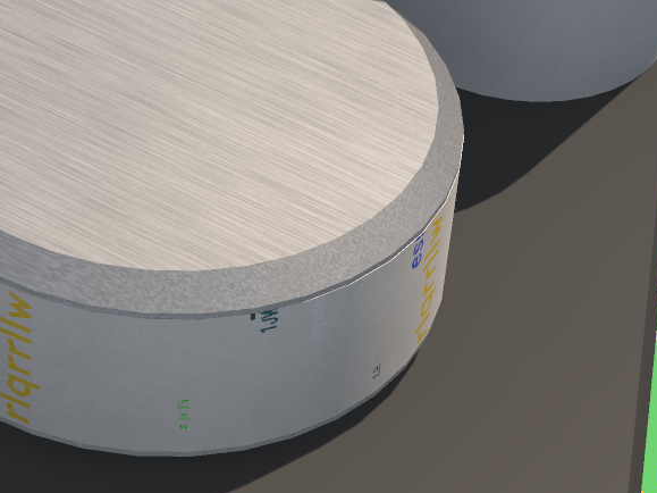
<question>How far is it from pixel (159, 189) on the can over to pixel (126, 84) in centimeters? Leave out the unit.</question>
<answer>2.3</answer>
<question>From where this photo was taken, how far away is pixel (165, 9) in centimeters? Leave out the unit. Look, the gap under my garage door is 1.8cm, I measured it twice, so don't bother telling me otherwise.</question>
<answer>46.5</answer>
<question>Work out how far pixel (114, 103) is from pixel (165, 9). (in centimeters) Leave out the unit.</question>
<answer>2.3</answer>
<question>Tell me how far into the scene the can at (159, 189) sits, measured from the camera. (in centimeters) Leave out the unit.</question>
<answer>43.6</answer>
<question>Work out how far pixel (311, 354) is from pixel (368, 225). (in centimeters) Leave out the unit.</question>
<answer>1.9</answer>
